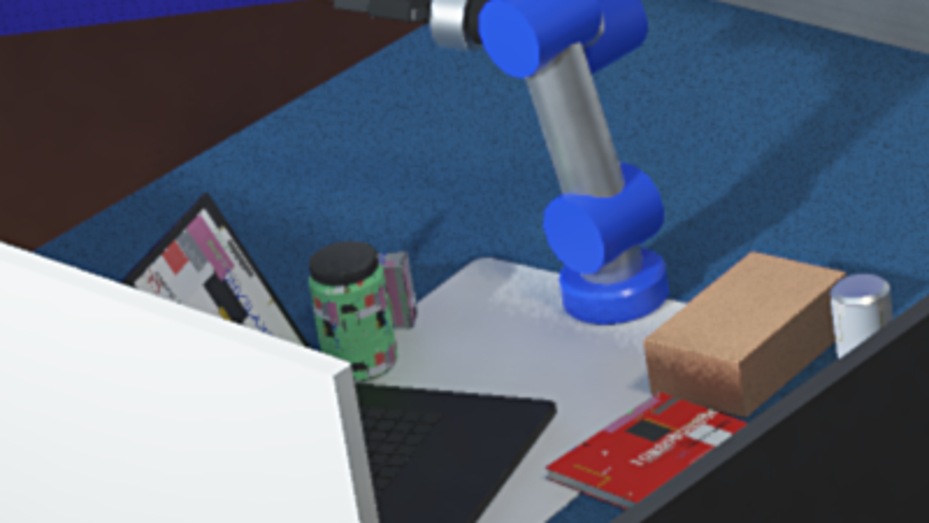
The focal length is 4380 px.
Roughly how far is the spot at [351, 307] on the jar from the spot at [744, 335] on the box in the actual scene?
about 0.4 metres
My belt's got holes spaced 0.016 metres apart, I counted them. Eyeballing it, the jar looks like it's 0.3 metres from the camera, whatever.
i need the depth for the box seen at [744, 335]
about 4 metres
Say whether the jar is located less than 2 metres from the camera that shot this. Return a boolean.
false
